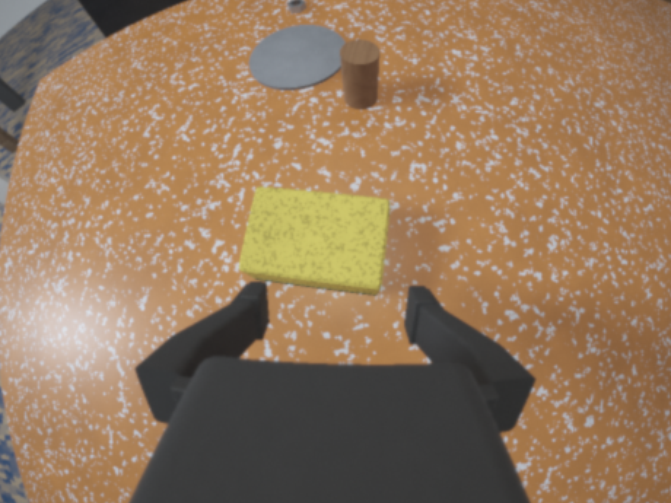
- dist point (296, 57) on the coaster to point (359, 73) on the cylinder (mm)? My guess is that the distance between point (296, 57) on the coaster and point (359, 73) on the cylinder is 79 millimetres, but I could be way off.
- They're about 105 millimetres apart.
